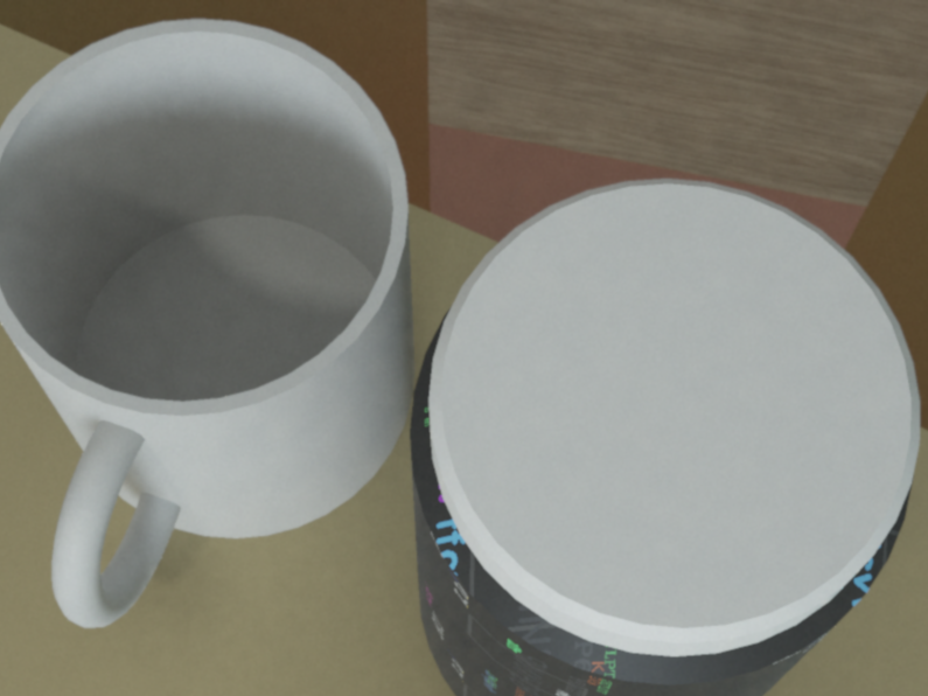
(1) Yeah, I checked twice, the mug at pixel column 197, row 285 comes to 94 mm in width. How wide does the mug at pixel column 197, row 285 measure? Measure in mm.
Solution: 94 mm
